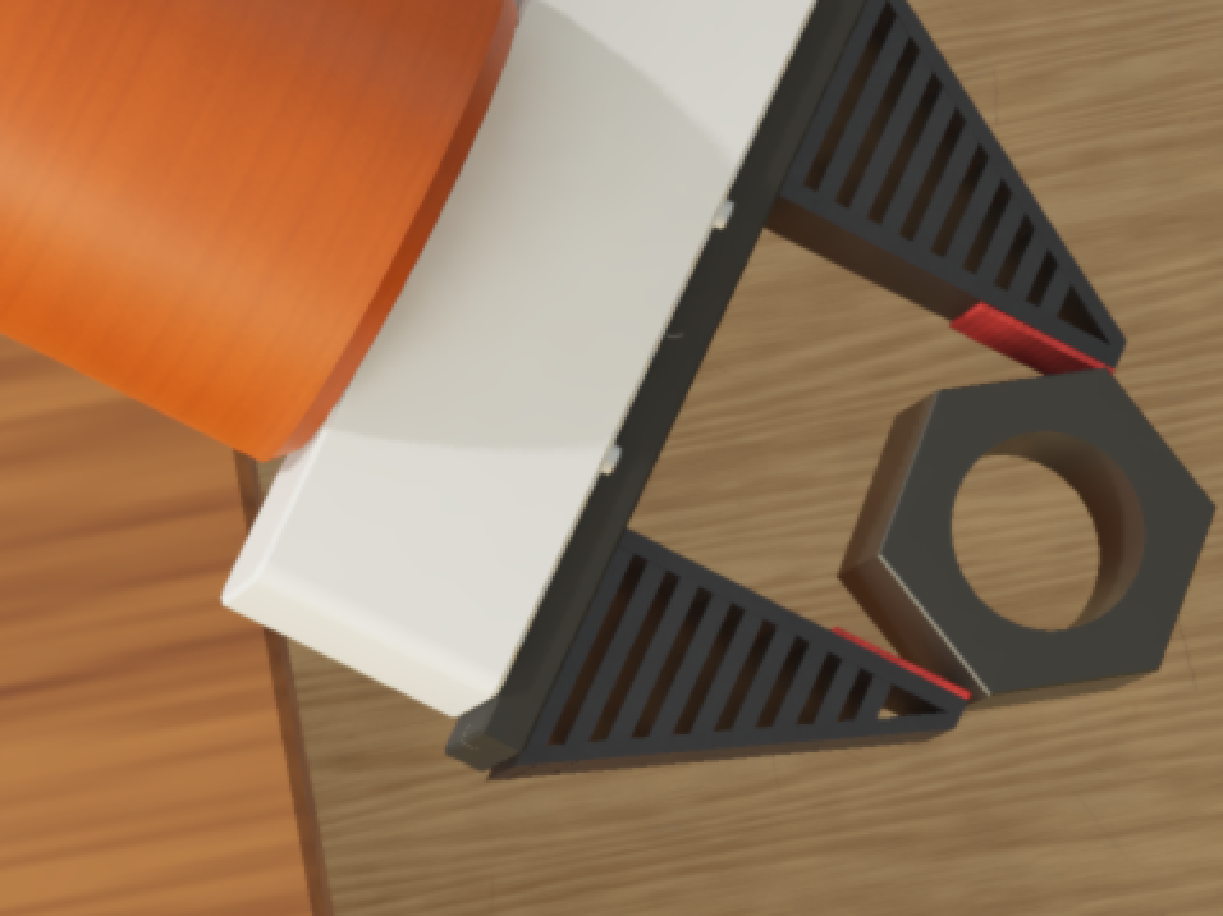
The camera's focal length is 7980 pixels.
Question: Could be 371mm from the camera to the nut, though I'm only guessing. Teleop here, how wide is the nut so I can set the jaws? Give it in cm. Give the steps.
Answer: Distance ≈ 99.1 cm
Edge pixels: (870, 481), (1186, 593)
Size in the image = sqrt((1186 - 870)^2 + (593 - 481)^2) = 335 px
Physical size = distance * size in the image / focal length = 99.1 * 335 / 7980 = 4.2 cm
